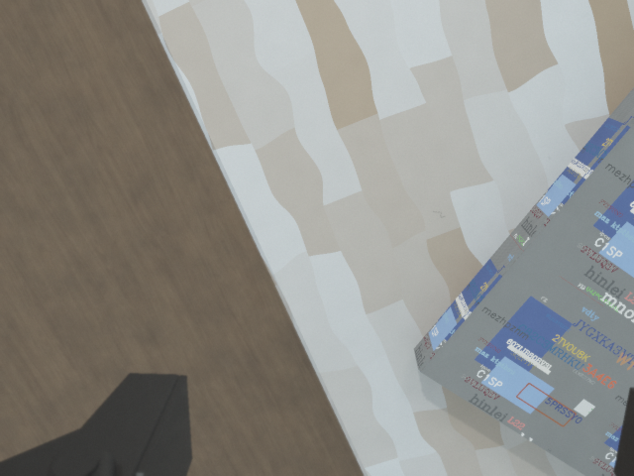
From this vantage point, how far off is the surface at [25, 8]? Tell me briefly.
Its depth is about 100 centimeters.
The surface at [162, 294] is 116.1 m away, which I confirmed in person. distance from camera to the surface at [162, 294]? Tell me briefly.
About 116.1 centimeters, going by the photo. Is 116.1 m a typo?
